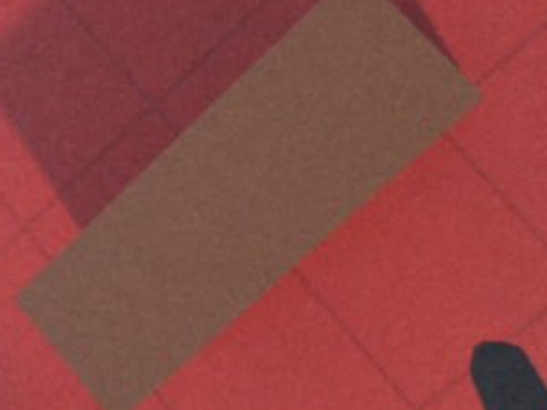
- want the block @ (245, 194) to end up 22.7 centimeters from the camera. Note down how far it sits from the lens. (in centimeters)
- The distance between the lens and the block @ (245, 194) is 20.2 centimeters.
